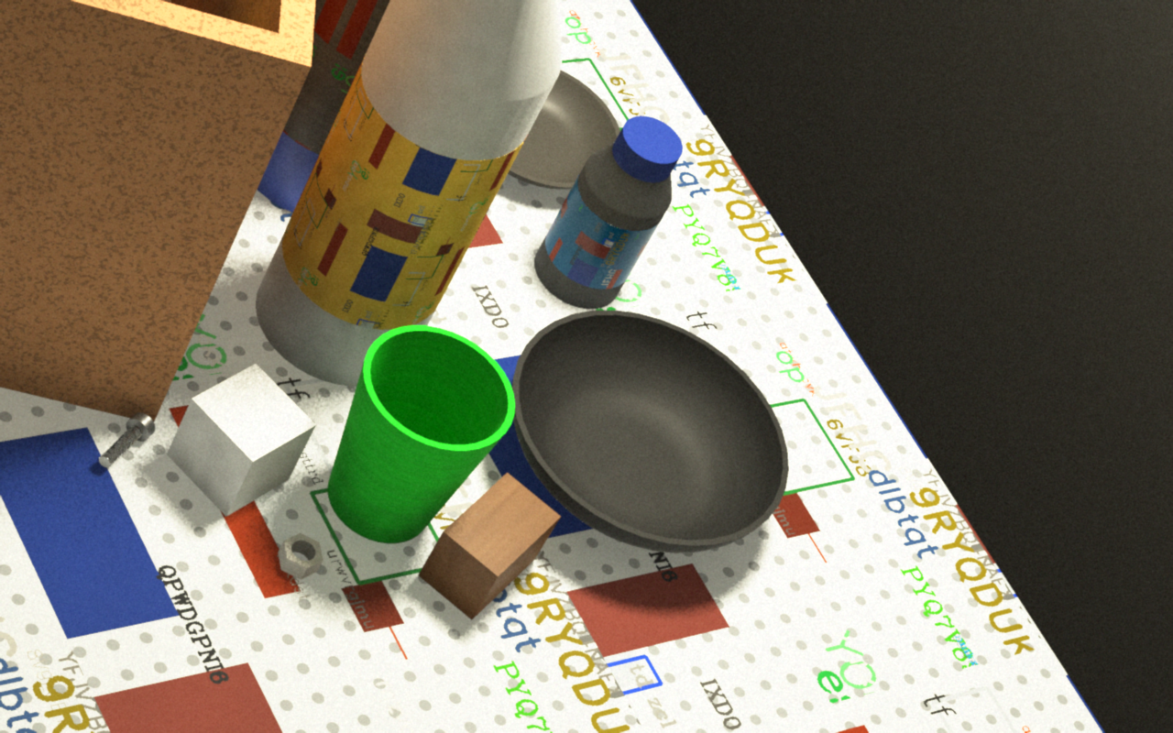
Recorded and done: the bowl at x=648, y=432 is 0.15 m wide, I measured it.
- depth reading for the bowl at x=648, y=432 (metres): 1.58
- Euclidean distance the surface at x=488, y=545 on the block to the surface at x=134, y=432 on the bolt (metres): 0.18
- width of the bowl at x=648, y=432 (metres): 0.15
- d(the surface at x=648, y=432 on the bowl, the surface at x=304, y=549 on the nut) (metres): 0.22
